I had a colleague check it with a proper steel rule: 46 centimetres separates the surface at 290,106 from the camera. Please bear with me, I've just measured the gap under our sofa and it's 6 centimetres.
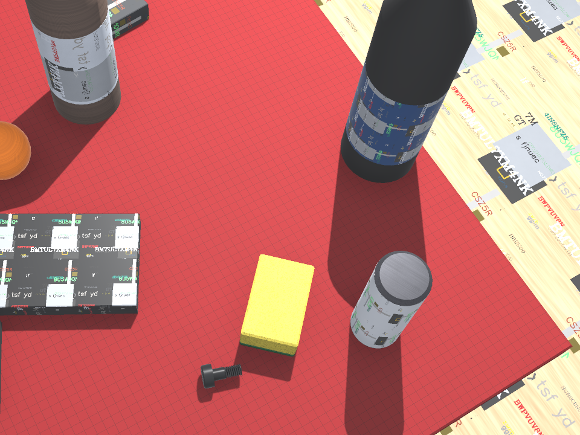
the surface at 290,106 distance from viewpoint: 46 centimetres.
